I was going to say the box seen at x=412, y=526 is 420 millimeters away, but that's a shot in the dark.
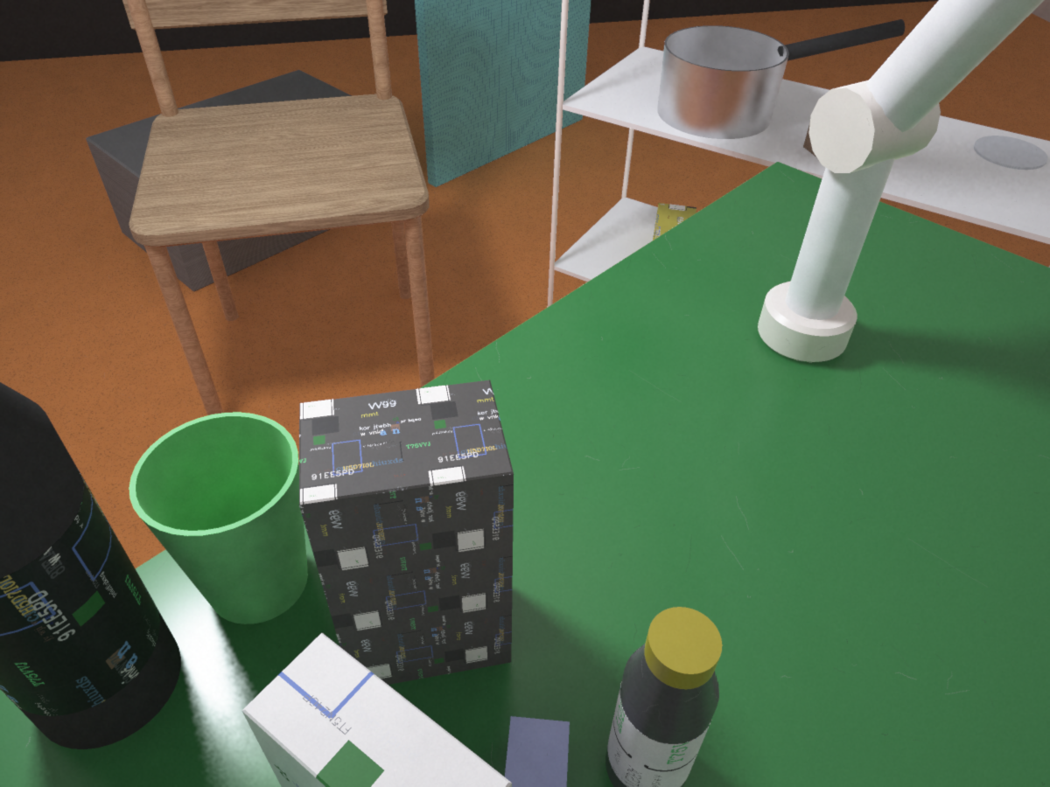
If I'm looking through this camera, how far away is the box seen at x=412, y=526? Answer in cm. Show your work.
True span ≈ 8.9 cm
Edge pixels: (311, 547), (513, 523)
Span in the image = sqrt((513 - 311)^2 + (547 - 523)^2) = 203 px
Focal length ≈ 790 px
Distance from the camera = focal length * true span / span in the image = 790 * 8.9 / 203 = 34.6 cm
